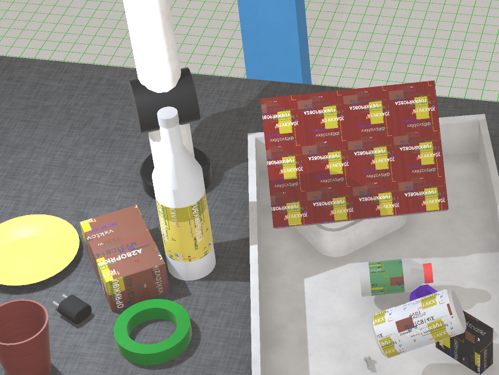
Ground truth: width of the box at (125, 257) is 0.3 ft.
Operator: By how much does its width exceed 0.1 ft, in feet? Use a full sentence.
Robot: That comes to 0.2 ft.
